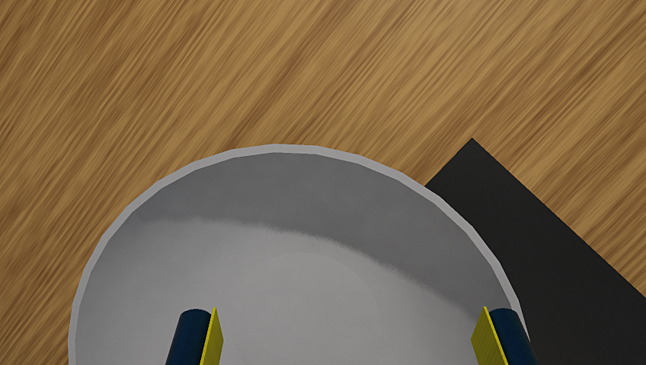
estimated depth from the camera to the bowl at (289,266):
19.7 centimeters
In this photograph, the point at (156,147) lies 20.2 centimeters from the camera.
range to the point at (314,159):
15.2 centimeters
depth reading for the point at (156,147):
20.2 centimeters
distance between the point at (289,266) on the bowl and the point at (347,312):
3.5 centimeters
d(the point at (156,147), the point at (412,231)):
12.6 centimeters
